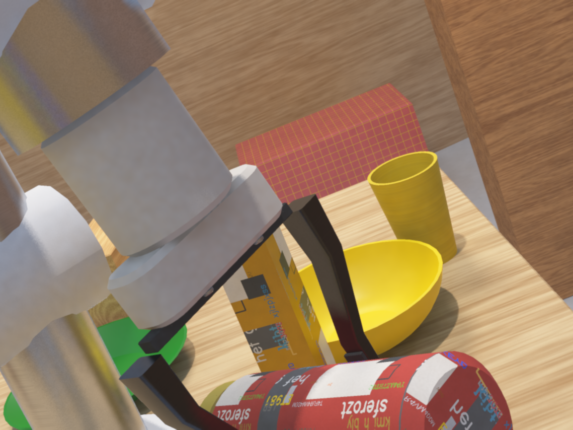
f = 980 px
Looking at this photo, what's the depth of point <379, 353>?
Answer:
about 0.773 meters
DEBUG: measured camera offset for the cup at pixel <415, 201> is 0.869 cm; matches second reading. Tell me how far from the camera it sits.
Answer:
That 0.869 cm doesn't fit this picture. I'd estimate 0.869 meters.
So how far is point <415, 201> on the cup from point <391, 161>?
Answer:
about 0.065 meters
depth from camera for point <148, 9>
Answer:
about 3.471 meters
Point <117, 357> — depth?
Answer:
about 0.968 meters
